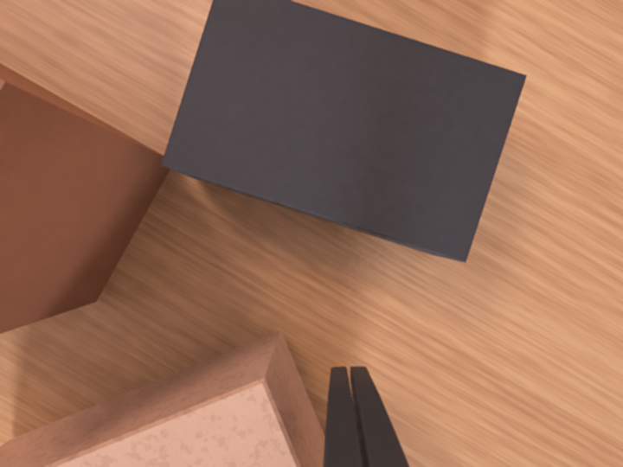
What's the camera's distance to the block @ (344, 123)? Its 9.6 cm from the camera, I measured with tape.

9.6 cm

